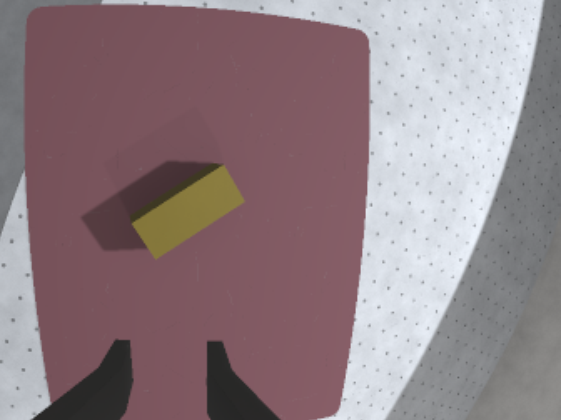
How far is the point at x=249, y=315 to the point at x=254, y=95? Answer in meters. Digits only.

0.239

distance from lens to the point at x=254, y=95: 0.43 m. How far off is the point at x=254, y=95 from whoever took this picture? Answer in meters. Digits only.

0.43

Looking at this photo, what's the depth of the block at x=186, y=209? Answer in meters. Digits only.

0.376

